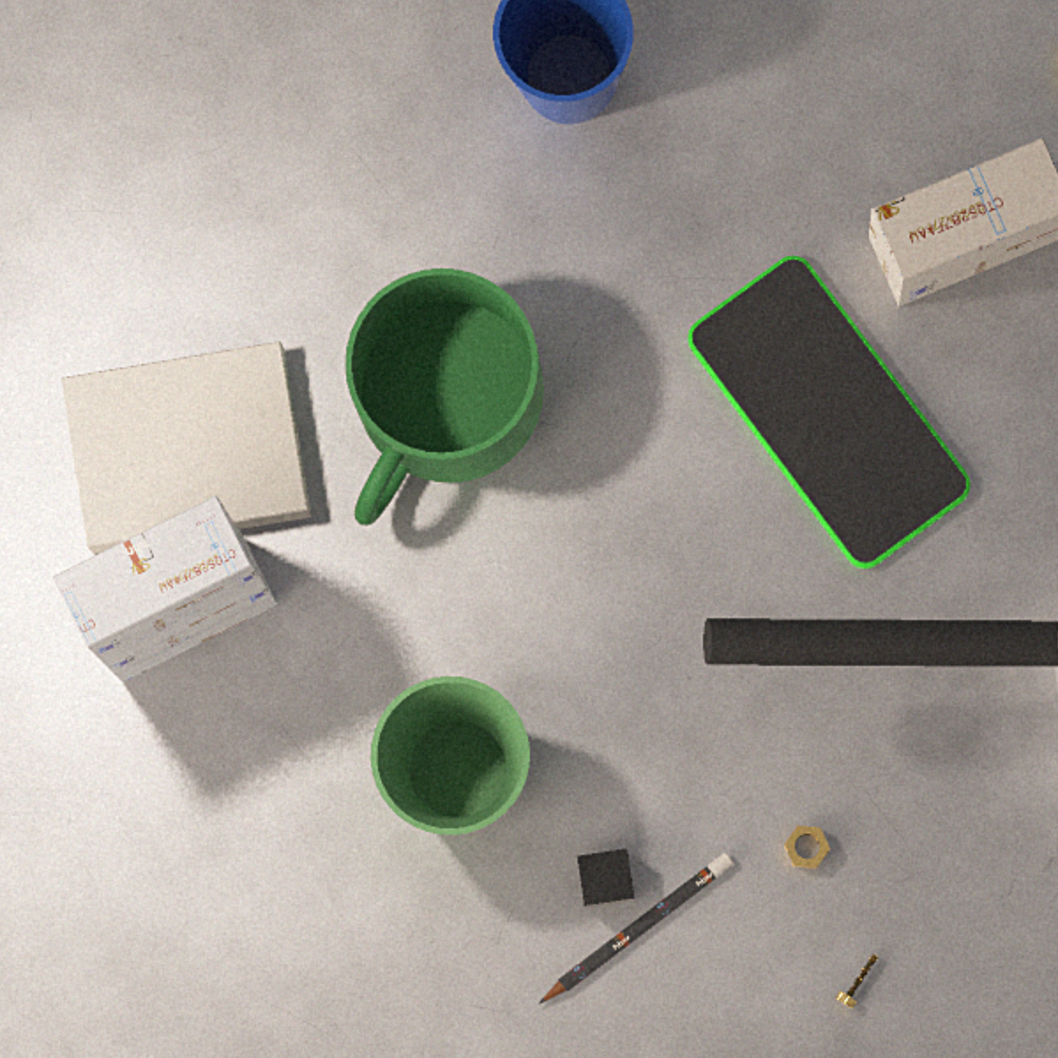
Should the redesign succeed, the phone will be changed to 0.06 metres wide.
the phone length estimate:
0.15 metres
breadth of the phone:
0.07 metres
